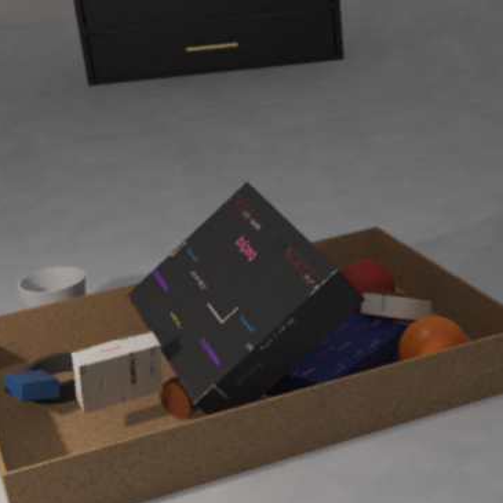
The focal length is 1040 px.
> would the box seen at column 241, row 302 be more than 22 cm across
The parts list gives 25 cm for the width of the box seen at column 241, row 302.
Yes
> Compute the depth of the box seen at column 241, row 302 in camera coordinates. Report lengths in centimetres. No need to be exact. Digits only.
140
